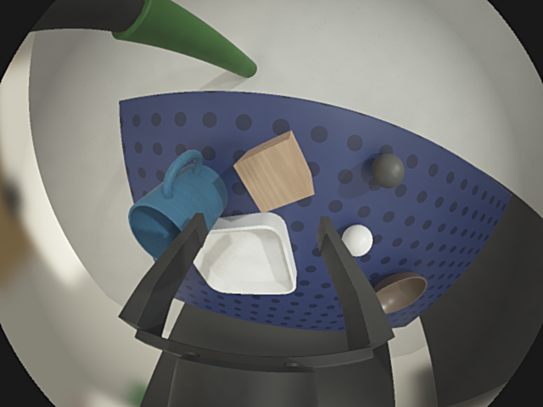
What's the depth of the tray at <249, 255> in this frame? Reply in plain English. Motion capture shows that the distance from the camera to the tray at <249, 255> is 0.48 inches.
That 0.48 inches doesn't fit this picture. I'd estimate 11.6 inches.
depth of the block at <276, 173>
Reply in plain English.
The block at <276, 173> sits about 6.3 inches away.
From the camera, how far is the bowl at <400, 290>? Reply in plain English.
Roughly 11.9 inches.
